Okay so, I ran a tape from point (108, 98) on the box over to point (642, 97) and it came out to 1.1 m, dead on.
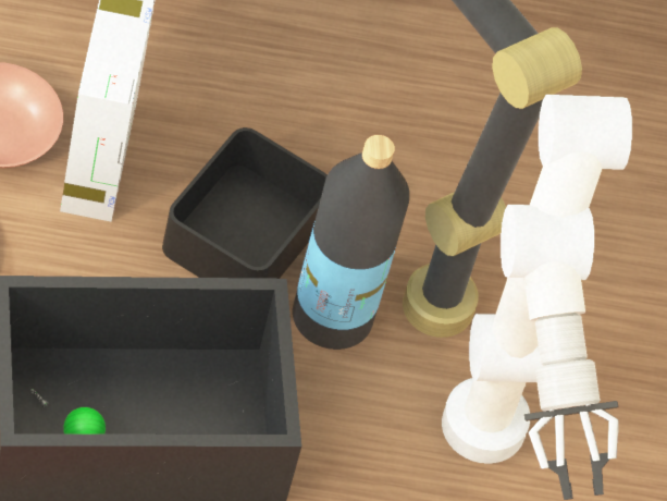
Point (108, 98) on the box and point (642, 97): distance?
1.1 m
